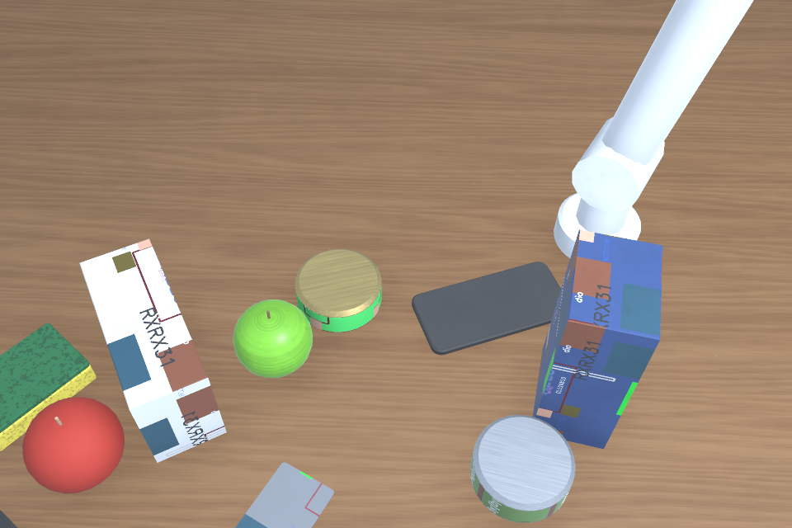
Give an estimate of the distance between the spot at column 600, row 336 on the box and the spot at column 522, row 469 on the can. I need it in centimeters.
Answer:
Roughly 14.4cm
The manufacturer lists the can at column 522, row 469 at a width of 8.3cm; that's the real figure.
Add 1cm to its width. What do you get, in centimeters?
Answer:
9.3cm
